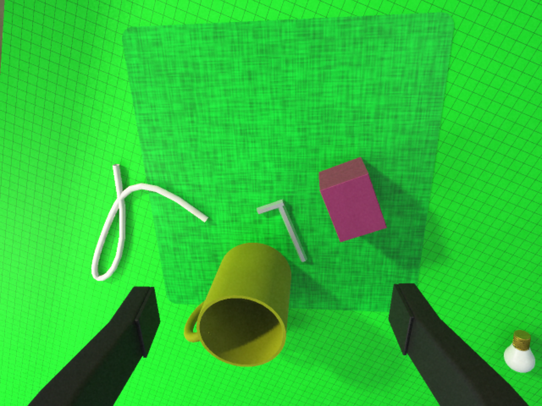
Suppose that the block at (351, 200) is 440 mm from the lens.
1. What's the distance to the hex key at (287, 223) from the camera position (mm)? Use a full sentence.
The hex key at (287, 223) has a depth from the camera of 533 mm.
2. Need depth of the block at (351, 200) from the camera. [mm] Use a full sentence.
The camera sees the block at (351, 200) at a depth of 440 mm.
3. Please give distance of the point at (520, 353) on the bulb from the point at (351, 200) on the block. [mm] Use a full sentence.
Measured in 3D, the distance from the point at (520, 353) on the bulb to the point at (351, 200) on the block is 383 mm.
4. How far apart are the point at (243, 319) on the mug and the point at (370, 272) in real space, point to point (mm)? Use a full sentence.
Measured in 3D, the distance from the point at (243, 319) on the mug to the point at (370, 272) is 209 mm.
